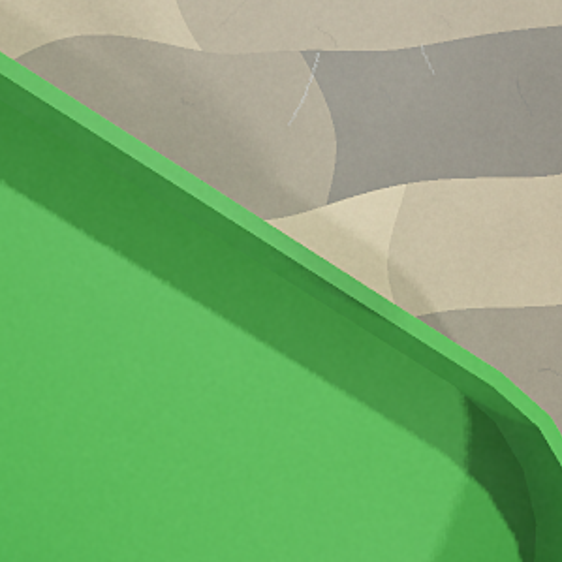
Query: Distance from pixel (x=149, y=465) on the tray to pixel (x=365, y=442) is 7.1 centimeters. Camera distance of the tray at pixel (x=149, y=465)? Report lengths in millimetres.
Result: Around 225mm
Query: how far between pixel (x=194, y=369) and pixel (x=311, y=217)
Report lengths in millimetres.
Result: Around 64mm
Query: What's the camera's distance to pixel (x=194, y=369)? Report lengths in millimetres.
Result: Around 232mm
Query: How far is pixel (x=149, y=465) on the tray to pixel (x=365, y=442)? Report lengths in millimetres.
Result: 71mm
